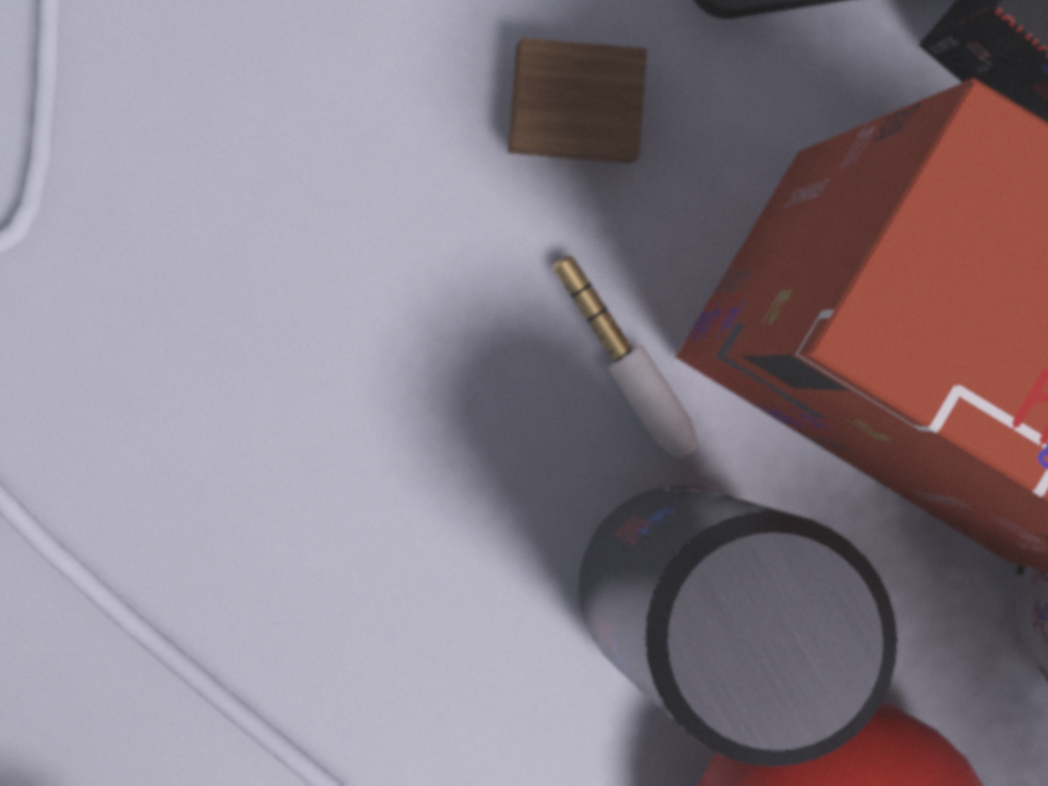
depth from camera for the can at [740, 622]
544 millimeters

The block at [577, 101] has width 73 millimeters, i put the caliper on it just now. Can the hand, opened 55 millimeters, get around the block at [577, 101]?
No

